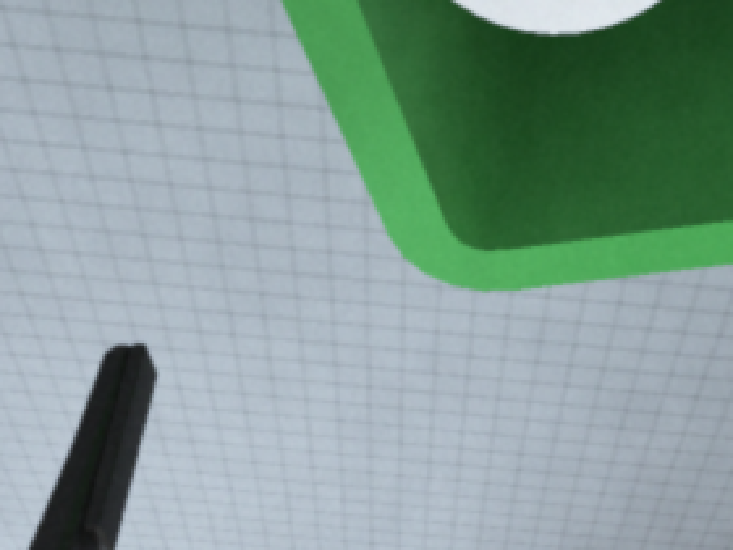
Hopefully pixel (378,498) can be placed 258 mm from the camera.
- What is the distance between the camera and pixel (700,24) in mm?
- The depth is 131 mm.
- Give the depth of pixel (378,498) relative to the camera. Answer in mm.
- It's 331 mm away.
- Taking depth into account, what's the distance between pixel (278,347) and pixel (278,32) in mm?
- Just about 96 mm.
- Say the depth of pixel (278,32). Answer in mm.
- 210 mm from the camera.
